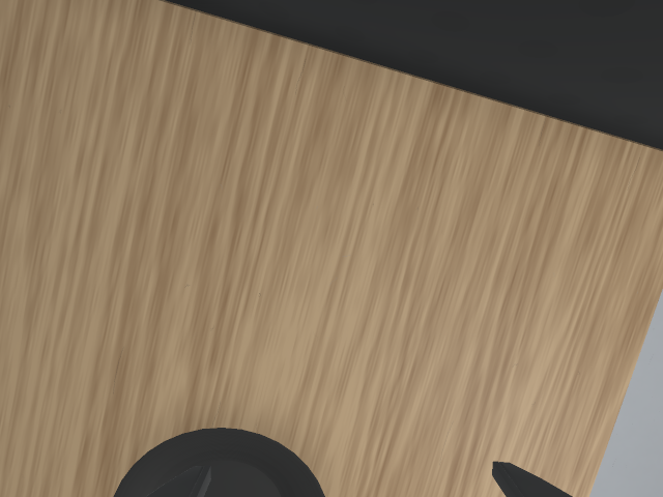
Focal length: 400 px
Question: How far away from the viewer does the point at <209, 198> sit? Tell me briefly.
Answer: The depth of the point at <209, 198> is 31.4 cm.

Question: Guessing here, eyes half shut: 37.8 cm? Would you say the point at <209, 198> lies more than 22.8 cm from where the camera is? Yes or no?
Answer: Yes

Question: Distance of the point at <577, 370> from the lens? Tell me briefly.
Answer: The point at <577, 370> sits 34.8 cm from the camera.

